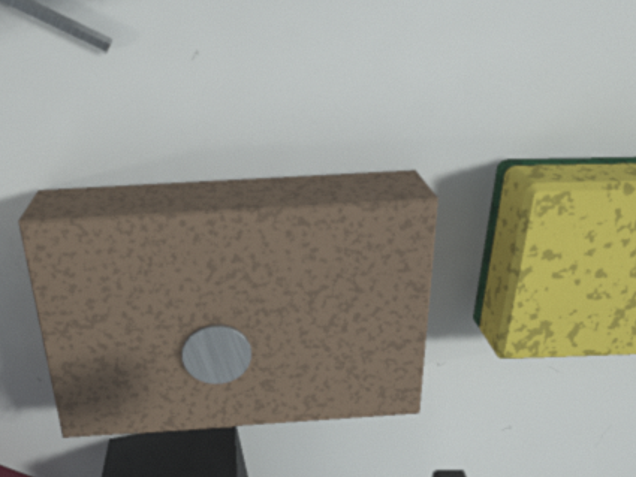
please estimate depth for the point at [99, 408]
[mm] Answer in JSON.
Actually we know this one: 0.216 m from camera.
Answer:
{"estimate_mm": 216}
